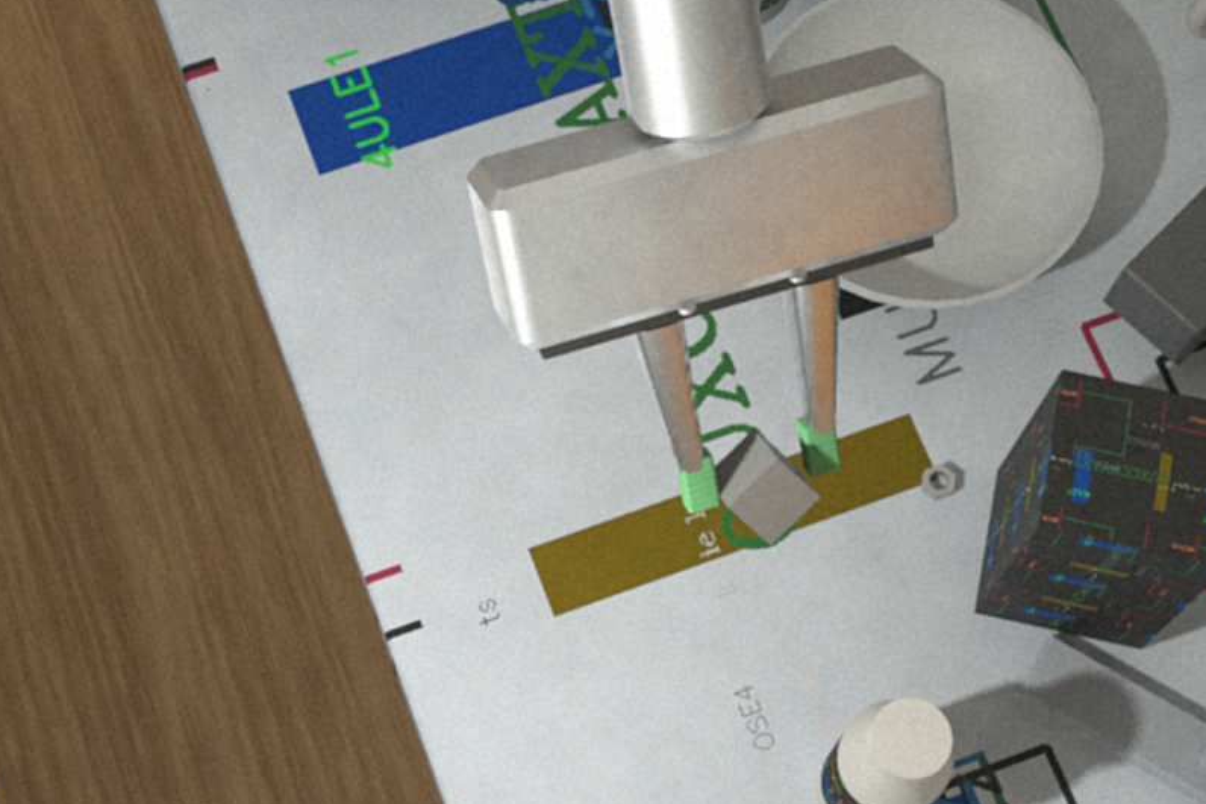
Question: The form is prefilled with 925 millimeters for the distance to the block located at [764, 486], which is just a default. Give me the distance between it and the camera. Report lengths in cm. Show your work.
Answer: Actual size ≈ 2.9 cm
Endpoints: (730, 453), (795, 521)
Apparent size = √((795 − 730)² + (521 − 453)²) = 94 px
Focal length ≈ 2450 px
Distance from the camera = focal length × actual size / apparent size = 2450 × 2.9 / 94 = 75.6 cm
